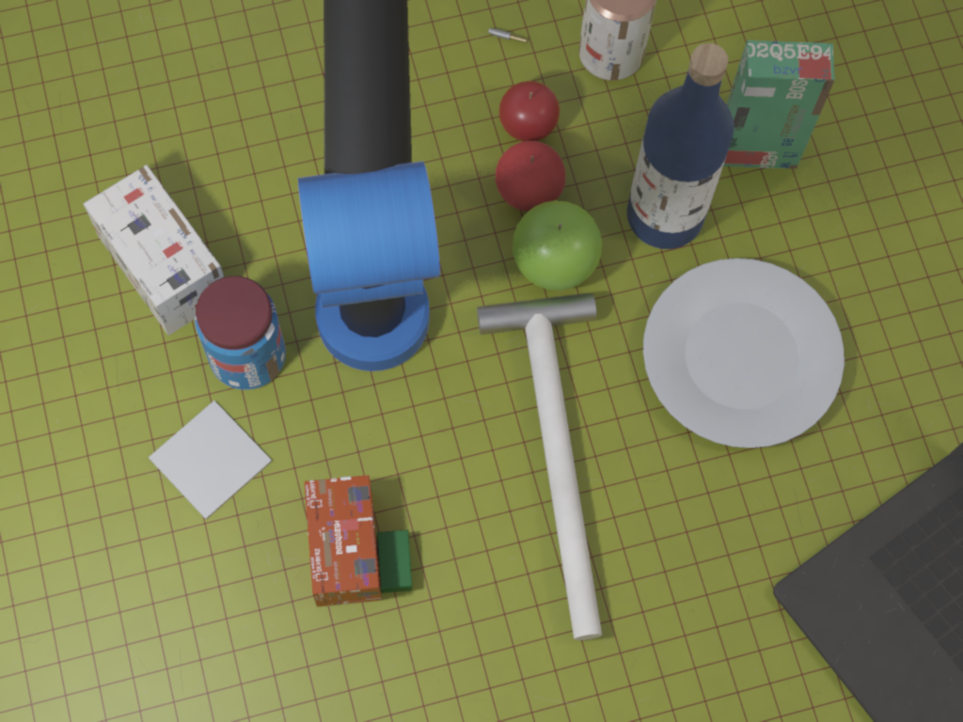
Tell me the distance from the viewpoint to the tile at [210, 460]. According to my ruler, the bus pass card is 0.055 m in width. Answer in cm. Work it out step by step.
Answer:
Real size ≈ 8.0 cm
Opposite edges: (177, 488), (242, 430)
Size in the image = √((242 - 177)² + (488 - 430)²) = 87 px
Focal length ≈ 1750 px
Distance from the camera = focal length × real size / size in the image = 1750 × 8.0 / 87 = 160.9 cm
